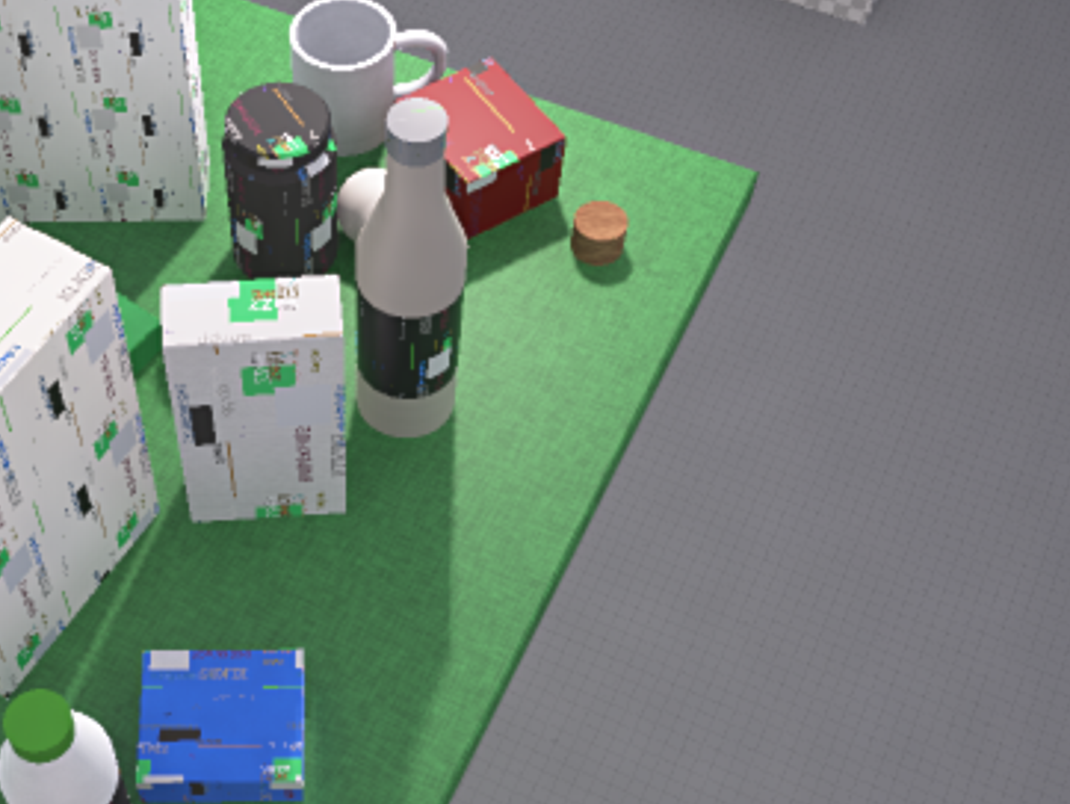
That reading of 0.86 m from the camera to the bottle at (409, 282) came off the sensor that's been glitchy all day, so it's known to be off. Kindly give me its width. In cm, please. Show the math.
Depth ≈ 85.7 cm
Edge pixels: (359, 267), (465, 267)
Size in pixels = 465 − 359 = 106 px
Focal length ≈ 1620 px
True size = depth × size in pixels ÷ focal length = 85.7 × 106 ÷ 1620 = 5.6 cm
